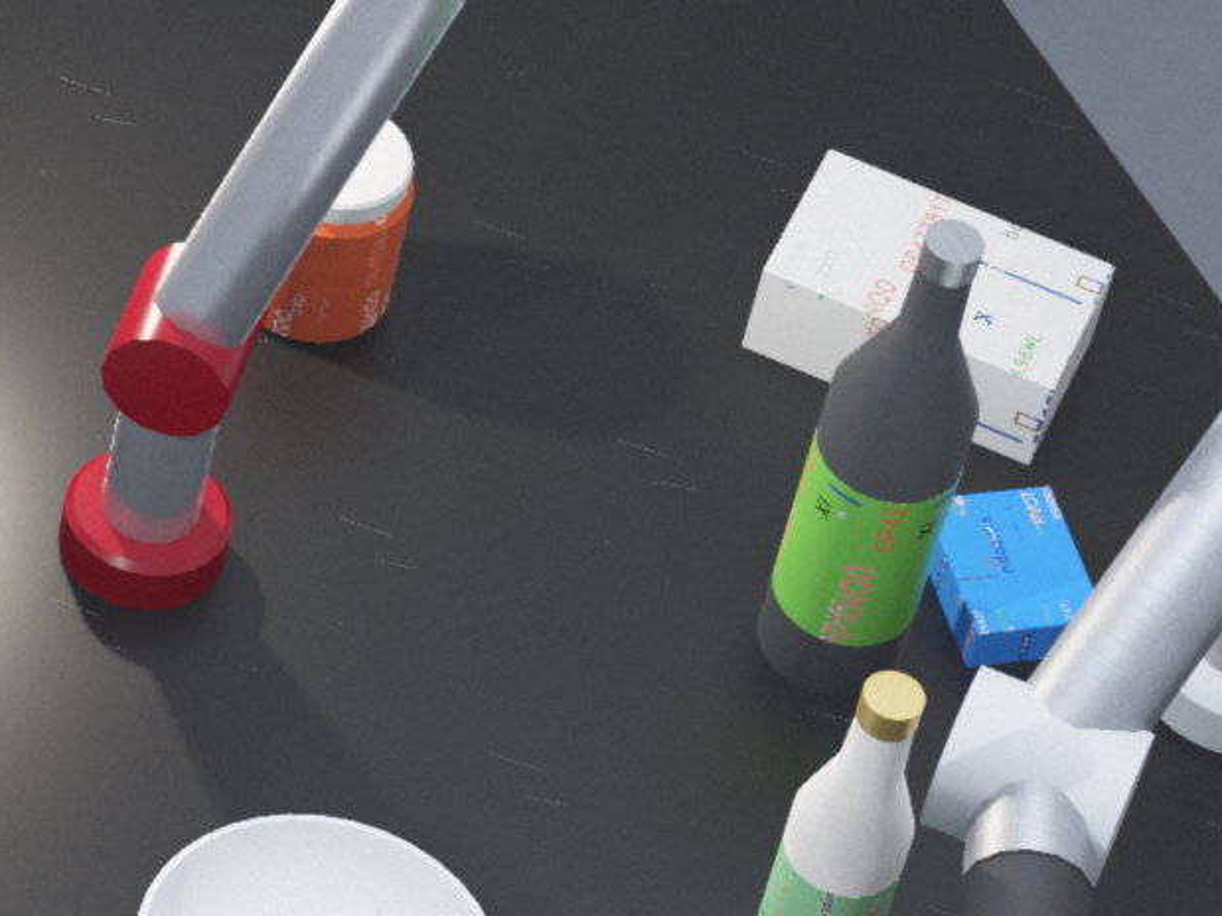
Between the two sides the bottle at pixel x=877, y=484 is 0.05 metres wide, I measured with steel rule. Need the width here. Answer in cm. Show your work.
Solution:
Real size = 5.0 cm (given)
No estimate is needed, so the answer is 5.0 cm.
